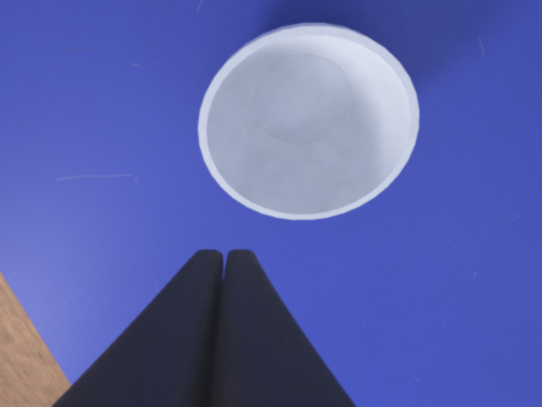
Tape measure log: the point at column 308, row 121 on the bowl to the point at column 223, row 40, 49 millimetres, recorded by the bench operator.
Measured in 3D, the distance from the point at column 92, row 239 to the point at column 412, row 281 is 180 millimetres.
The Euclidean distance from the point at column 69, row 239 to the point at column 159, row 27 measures 127 millimetres.
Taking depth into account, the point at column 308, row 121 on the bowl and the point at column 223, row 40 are 49 millimetres apart.
